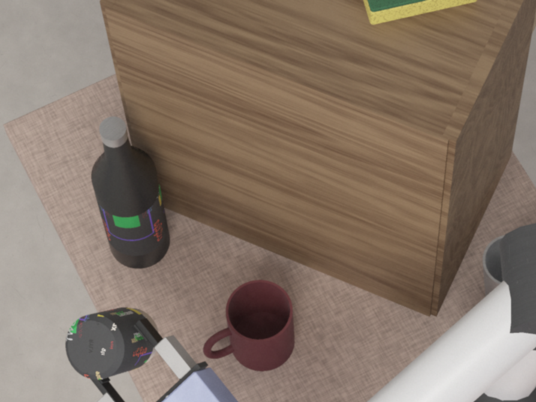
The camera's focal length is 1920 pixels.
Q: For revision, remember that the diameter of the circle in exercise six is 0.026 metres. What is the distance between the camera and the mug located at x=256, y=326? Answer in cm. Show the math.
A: Actual size ≈ 8.6 cm
Edges: (226, 316), (294, 334)
Size in pixels = √((294 − 226)² + (334 − 316)²) = 70 px
Depth = focal length × actual size / size in pixels = 1920 × 8.6 / 70 = 235.9 cm
